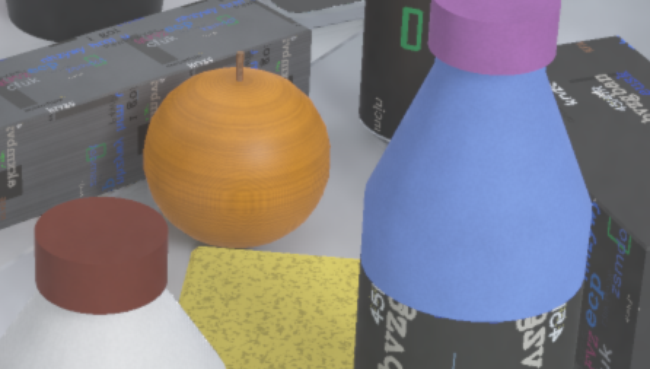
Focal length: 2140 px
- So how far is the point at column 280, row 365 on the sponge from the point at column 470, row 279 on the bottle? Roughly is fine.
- Just about 13 cm.
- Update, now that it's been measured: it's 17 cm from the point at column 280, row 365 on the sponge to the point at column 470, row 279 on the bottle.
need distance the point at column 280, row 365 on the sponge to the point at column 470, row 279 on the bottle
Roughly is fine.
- That's given as 17 cm.
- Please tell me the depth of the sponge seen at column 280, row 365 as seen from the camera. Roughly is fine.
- It's 79 cm away.
